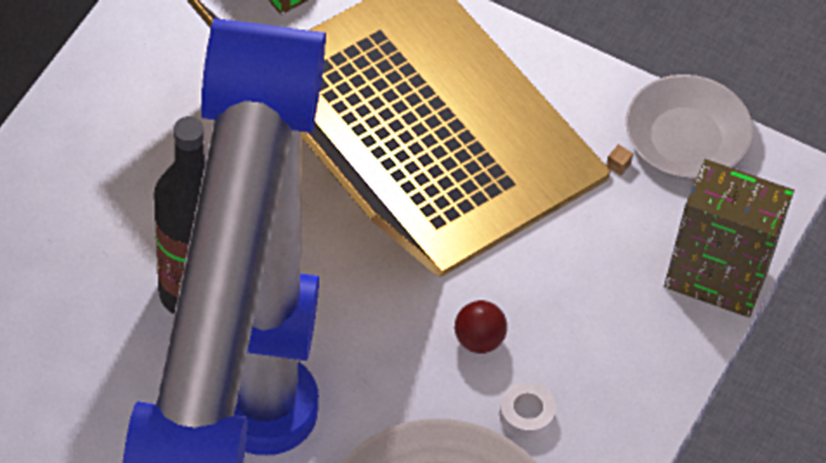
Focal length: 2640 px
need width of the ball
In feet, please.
0.2
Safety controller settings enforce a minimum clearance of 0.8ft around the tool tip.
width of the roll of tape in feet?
0.2
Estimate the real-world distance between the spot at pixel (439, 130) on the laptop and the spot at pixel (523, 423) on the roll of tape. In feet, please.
1.3
